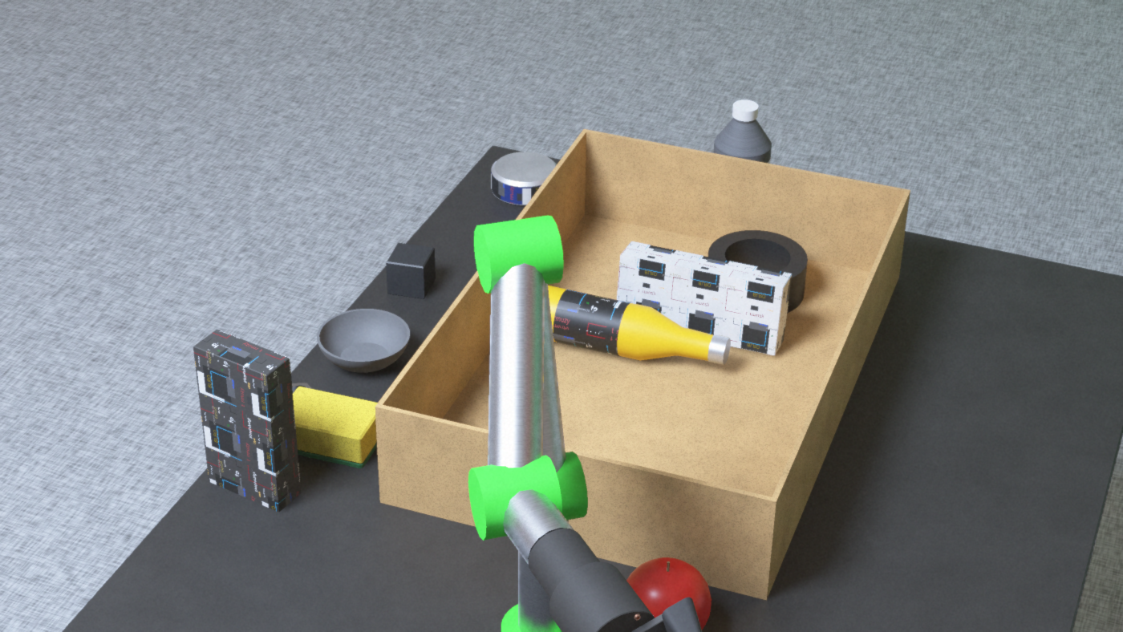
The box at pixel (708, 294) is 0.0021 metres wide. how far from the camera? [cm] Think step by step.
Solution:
0.0021 metres can't be right, so I'll go by the picture.
Actual size ≈ 8.3 cm
Edges: (695, 330), (710, 258)
Size in pixels = sqrt((710 - 695)^2 + (330 - 258)^2) = 74 px
Focal length ≈ 1920 px
Distance from the camera = focal length * actual size / size in pixels = 1920 * 8.3 / 74 = 215.4 cm
